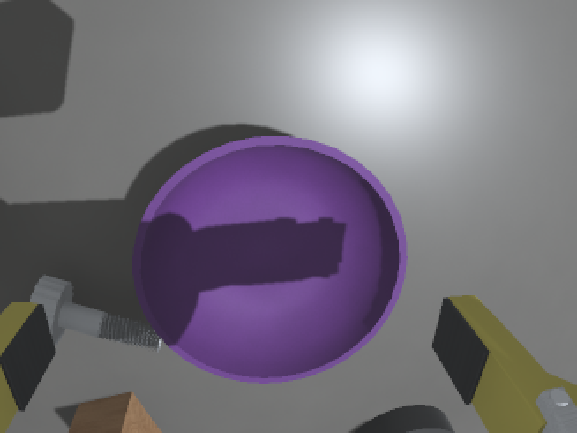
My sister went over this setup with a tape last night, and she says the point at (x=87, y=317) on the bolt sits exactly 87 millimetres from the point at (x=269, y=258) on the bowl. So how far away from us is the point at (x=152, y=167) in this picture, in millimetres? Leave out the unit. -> 175
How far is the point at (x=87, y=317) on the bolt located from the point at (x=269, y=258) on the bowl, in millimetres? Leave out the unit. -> 87
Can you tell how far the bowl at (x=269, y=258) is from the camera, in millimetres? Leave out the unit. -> 191
